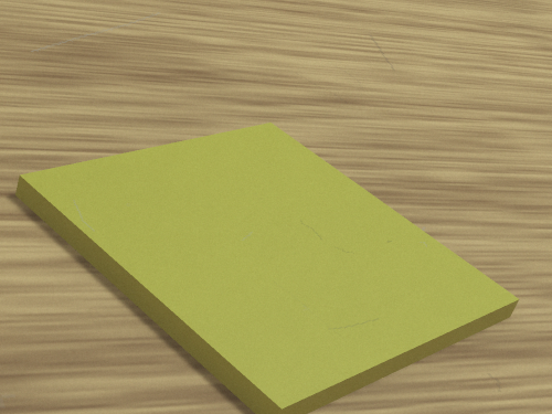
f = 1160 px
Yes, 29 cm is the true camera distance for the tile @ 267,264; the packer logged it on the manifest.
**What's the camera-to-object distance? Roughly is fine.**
29 cm

